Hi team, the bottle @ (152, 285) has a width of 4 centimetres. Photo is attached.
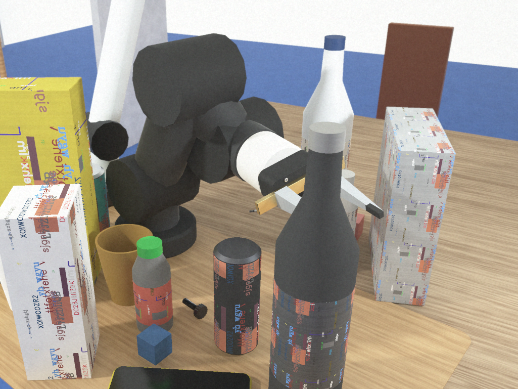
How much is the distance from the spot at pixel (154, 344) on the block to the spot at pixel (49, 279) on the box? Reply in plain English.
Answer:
From the spot at pixel (154, 344) on the block to the spot at pixel (49, 279) on the box it is 13 centimetres.
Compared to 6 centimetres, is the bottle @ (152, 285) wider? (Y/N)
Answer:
N
